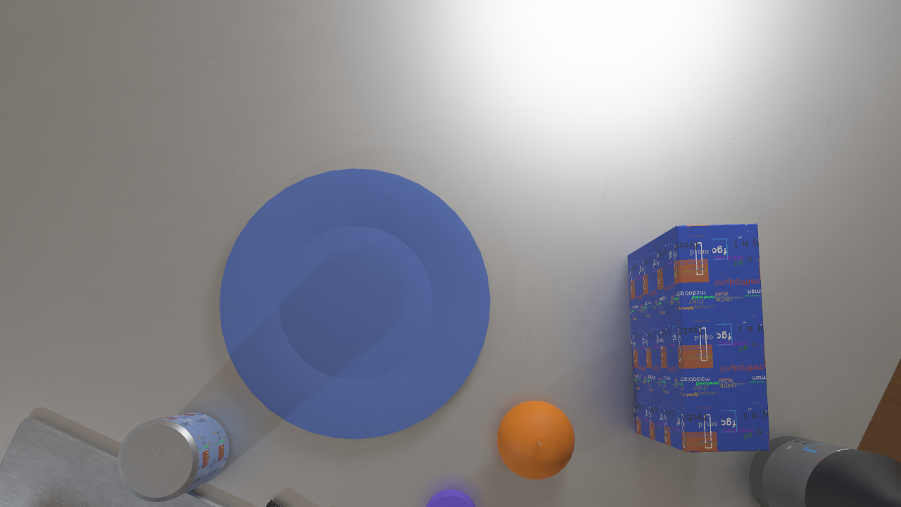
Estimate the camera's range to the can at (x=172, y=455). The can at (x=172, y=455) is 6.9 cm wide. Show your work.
True size ~ 6.9 cm, as given
Edge pixels: (155, 419), (190, 490)
Size in pixels = sqrt((190 - 155)**2 + (490 - 419)**2) = 79 px
Focal length ~ 1030 px
Distance = focal length * true size / size in pixels = 1030 * 6.9 / 79 = 90.0 cm
